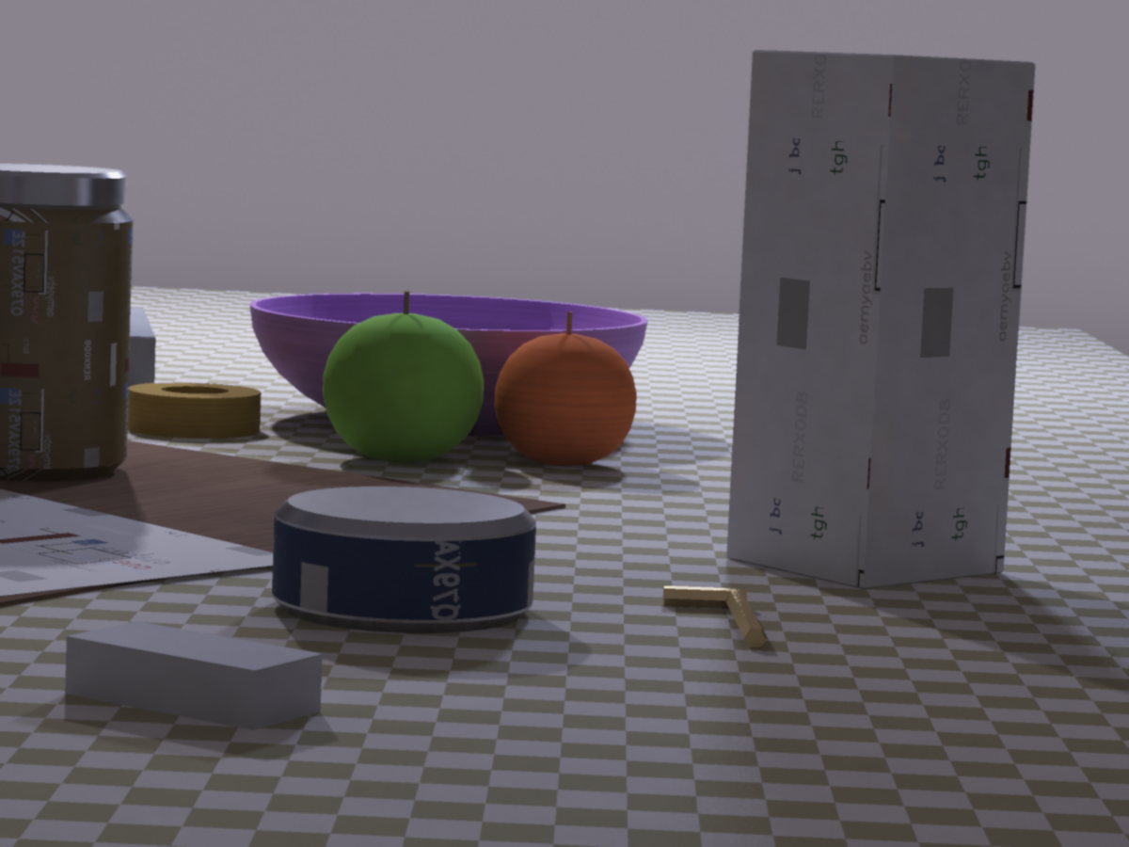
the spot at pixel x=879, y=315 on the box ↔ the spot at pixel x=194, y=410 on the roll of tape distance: 44 centimetres
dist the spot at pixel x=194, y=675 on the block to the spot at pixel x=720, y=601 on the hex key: 25 centimetres
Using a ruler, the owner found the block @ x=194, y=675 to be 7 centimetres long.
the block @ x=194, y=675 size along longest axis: 7 centimetres
